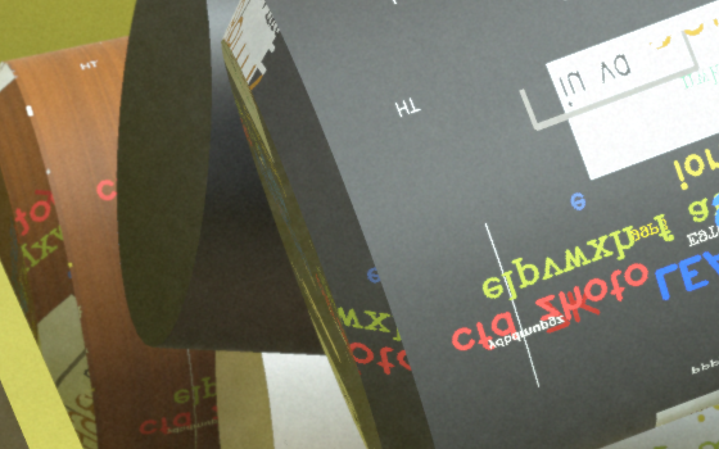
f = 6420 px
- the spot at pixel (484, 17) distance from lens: 82 centimetres
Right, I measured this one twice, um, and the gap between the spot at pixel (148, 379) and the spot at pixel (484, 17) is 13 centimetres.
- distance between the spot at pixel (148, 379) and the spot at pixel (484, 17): 13 centimetres
